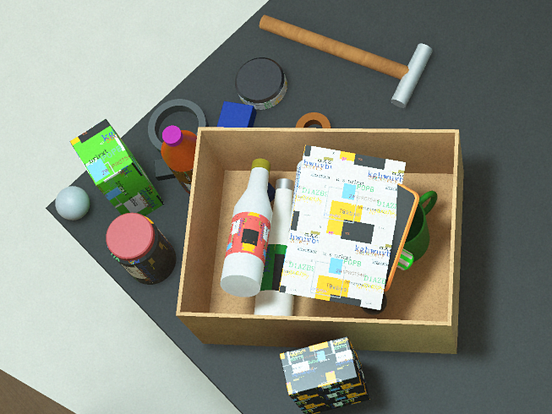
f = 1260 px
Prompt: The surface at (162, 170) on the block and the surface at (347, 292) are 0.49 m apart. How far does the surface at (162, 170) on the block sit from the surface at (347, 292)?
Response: 0.49 m

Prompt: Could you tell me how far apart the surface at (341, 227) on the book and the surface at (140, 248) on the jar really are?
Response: 0.36 m

